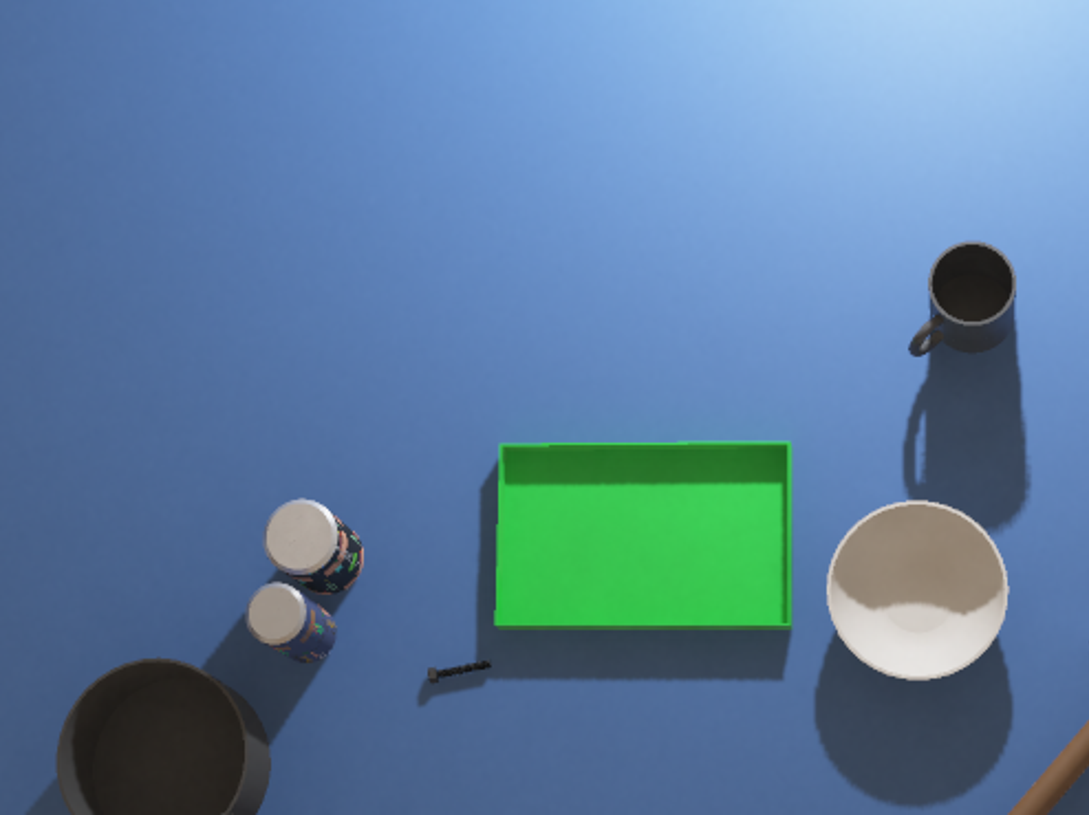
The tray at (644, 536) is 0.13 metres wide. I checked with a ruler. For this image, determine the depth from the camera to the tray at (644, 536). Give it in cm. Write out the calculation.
Actual size ≈ 13.0 cm (as stated)
Opposite edges: (643, 443), (643, 628)
Size in the image = 628 - 443 = 185 px
Focal length ≈ 2930 px
Distance = focal length × actual size / size in the image = 2930 × 13.0 / 185 = 205.9 cm
